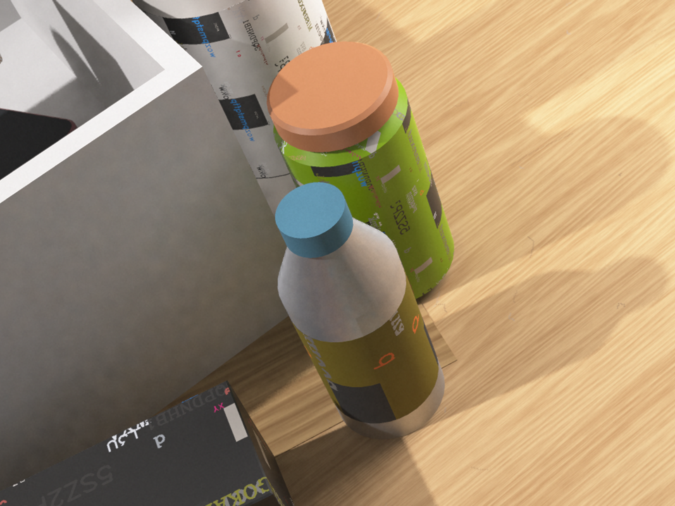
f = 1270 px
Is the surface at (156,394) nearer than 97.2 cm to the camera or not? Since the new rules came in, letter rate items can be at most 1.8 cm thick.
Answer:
yes
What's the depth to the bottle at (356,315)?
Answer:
53.5 cm
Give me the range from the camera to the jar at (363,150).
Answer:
56.9 cm
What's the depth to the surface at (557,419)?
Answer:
59.1 cm
